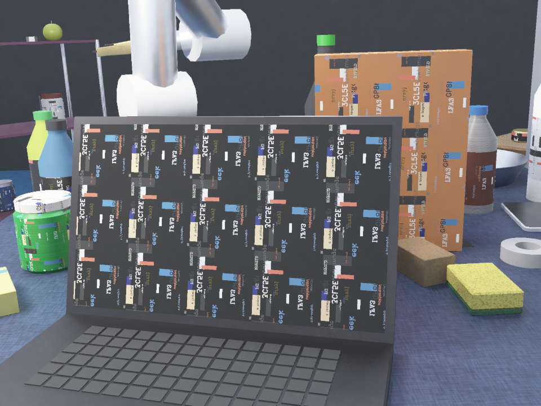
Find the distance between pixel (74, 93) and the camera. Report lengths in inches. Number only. 174.4
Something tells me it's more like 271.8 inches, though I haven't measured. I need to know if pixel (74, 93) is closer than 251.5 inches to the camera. yes
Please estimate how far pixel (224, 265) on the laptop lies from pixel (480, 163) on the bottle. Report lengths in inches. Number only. 21.9
